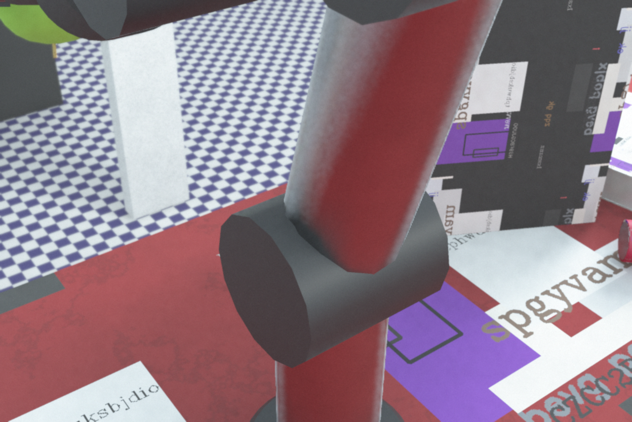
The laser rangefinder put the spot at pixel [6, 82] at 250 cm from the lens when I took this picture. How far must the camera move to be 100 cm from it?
150 cm.
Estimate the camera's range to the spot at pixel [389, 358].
55.9 cm.
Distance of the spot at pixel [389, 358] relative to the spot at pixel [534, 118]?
21.1 cm.
